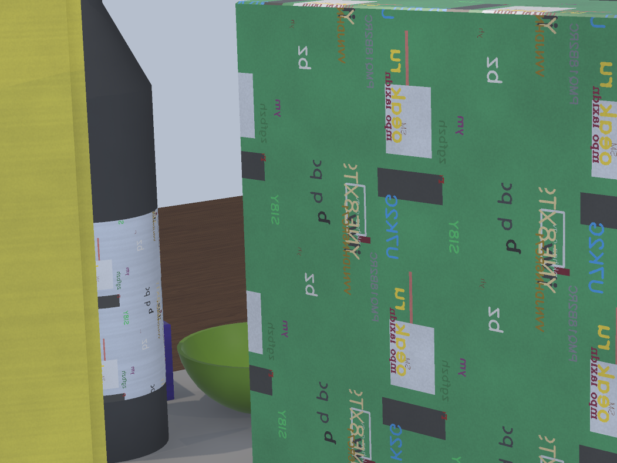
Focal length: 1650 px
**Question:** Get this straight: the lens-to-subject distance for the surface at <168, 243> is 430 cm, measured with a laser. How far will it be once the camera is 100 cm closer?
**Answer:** That would be 330 cm.

